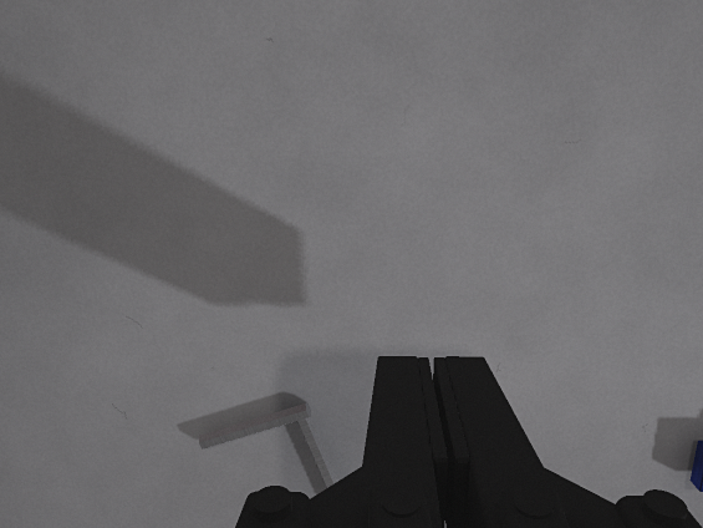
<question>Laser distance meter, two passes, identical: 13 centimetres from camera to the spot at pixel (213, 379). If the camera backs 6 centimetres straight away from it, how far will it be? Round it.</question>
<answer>19 centimetres.</answer>
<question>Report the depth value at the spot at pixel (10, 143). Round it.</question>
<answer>About 12 centimetres.</answer>
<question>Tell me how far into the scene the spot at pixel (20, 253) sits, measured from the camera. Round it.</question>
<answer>About 12 centimetres.</answer>
